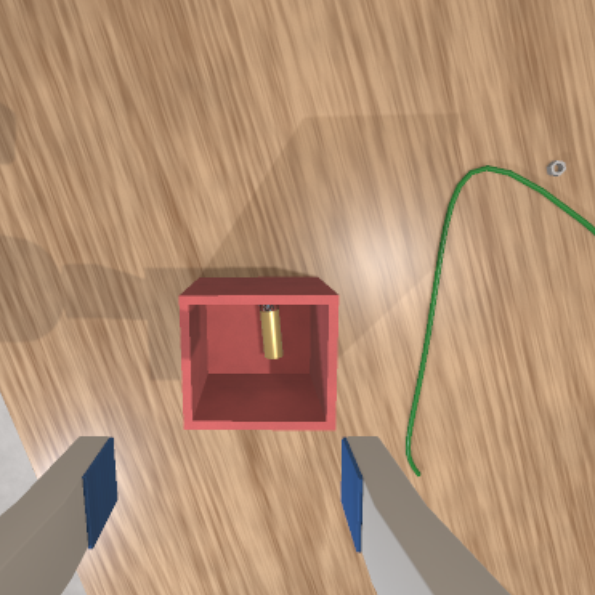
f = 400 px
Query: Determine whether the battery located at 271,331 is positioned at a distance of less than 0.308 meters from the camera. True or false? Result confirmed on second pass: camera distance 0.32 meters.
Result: false
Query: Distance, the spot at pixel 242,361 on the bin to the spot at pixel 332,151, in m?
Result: 0.183
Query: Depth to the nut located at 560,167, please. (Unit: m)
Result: 0.337
